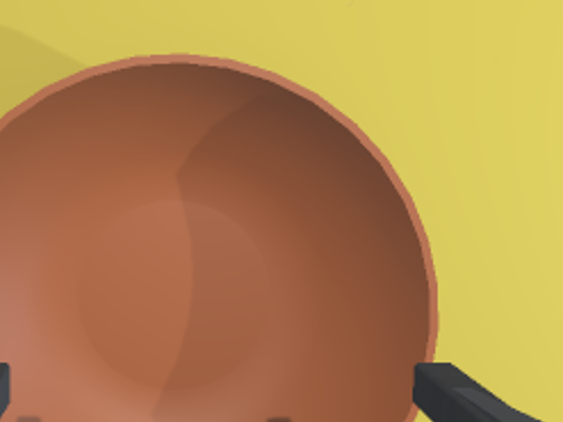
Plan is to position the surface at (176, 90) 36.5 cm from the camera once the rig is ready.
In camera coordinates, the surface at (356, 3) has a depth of 25.4 cm.
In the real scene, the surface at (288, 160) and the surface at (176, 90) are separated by 5 cm, point to point.
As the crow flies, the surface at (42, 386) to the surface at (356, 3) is 19.8 cm.
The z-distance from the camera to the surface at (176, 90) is 21.5 cm.
